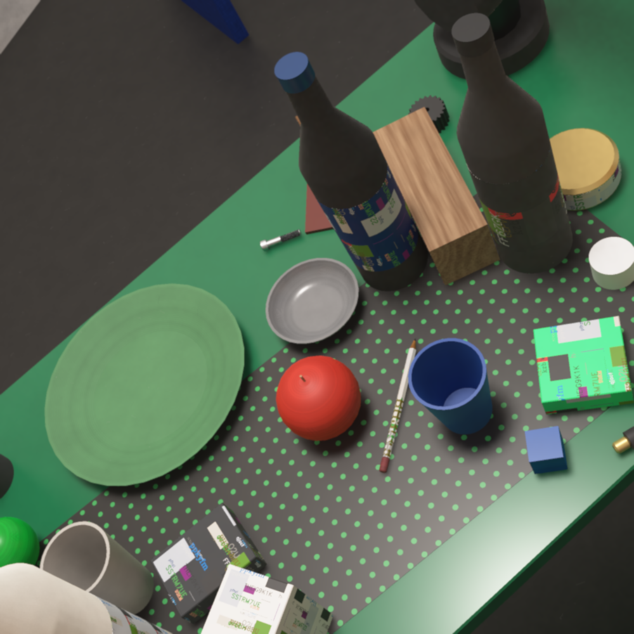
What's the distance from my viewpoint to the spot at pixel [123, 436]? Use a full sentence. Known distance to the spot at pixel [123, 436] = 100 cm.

Measured from the camera, the spot at pixel [123, 436] is 100 cm away.

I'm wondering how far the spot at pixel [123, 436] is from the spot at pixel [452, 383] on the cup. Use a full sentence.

The distance from the spot at pixel [452, 383] on the cup to the spot at pixel [123, 436] is 35.2 cm.

